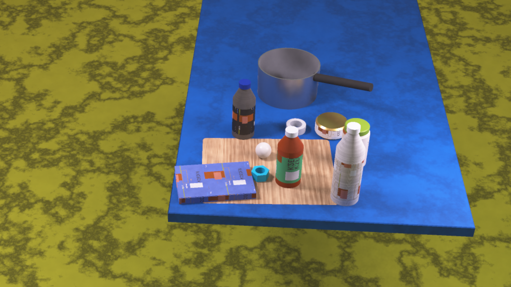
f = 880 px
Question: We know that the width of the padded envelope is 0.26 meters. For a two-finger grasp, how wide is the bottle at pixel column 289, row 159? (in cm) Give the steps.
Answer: Depth ≈ 206.9 cm
Edge pixels: (276, 156), (302, 158)
Apparent size = √((302 − 276)² + (158 − 156)²) = 26 px
Physical size = depth × apparent size / focal length = 206.9 × 26 / 880 = 6.1 cm
